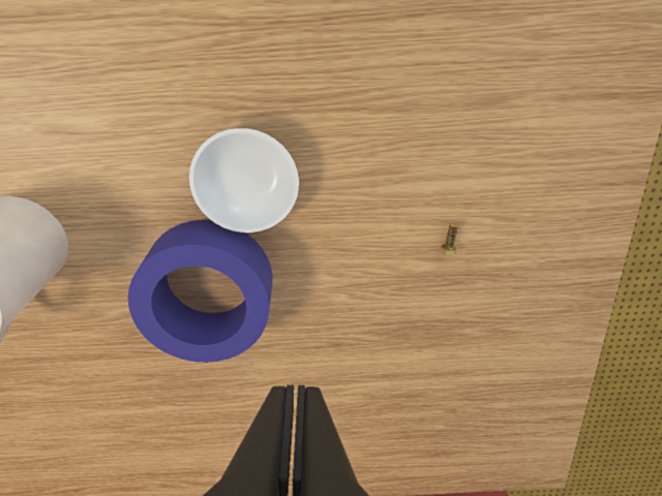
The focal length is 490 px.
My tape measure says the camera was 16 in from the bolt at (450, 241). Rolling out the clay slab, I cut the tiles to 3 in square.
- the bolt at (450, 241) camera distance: 16 in.
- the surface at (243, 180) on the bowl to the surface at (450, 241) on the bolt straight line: 7 in.
